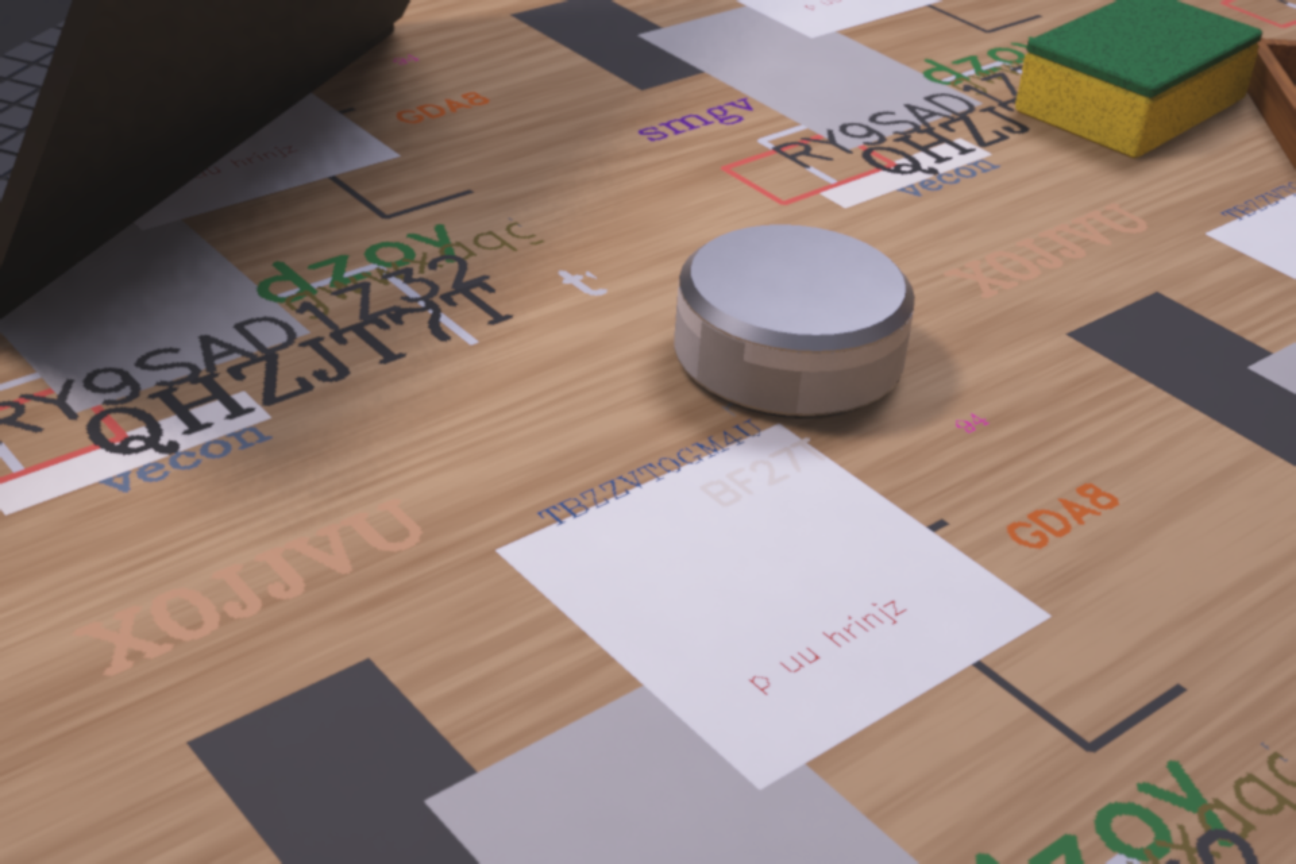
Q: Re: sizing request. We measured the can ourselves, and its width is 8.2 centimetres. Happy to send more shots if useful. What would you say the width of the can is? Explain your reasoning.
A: Actual size = 8.2 cm (your figure)
Answer: 8.2 cm
